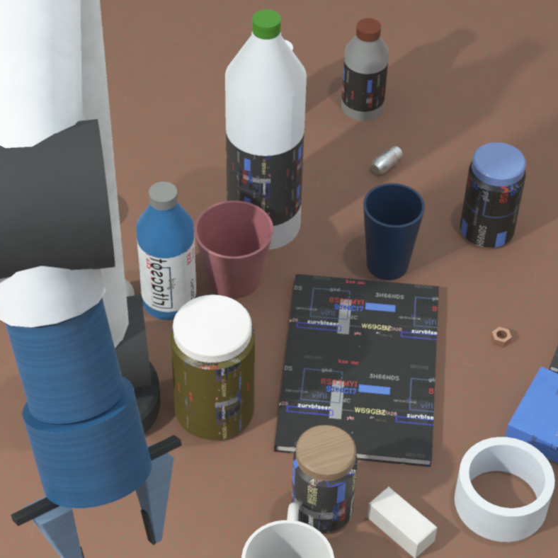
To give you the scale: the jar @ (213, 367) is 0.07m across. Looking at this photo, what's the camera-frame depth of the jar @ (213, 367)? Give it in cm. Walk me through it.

Actual size = 7.0 cm (your figure)
Opposite edges: (172, 367), (254, 367)
Size in the image = 254 − 172 = 82 px
Focal length ≈ 1480 px
Depth = focal length × actual size ÷ size in the image = 1480 × 7.0 ÷ 82 = 126.3 cm
